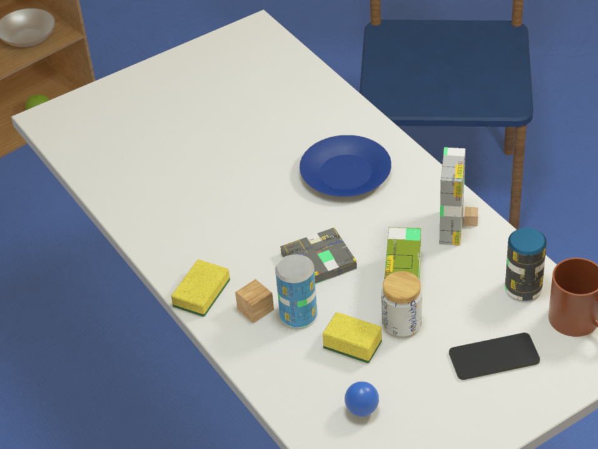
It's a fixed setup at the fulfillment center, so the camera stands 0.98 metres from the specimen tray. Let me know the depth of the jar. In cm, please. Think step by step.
Real span ≈ 11.3 cm
Edges: (401, 271), (401, 336)
Span in pixels = 336 − 271 = 65 px
Focal length ≈ 1380 px
Depth = focal length × real span / span in pixels = 1380 × 11.3 / 65 = 239.9 cm
